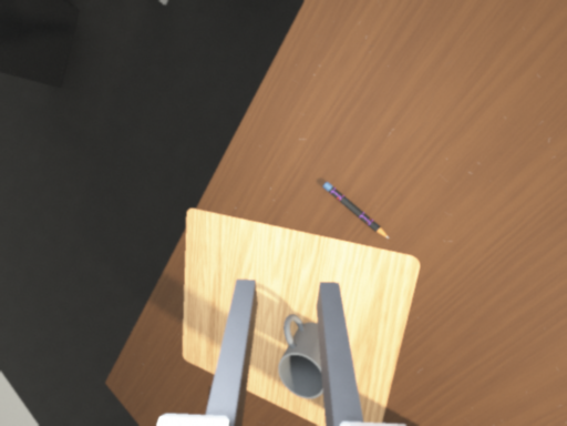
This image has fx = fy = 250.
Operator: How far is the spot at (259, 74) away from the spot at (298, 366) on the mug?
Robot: I'd say 1.394 meters.
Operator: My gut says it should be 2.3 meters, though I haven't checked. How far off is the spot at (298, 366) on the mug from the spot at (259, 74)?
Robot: approx 1.394 meters
